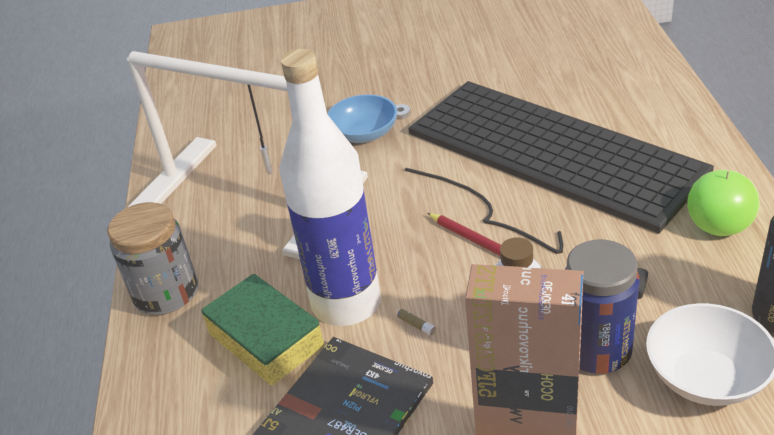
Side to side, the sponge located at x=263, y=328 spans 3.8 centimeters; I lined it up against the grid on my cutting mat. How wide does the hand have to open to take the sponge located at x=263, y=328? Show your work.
Real size ≈ 3.8 cm, as given
There's nothing to calculate: the width is 3.8 cm.
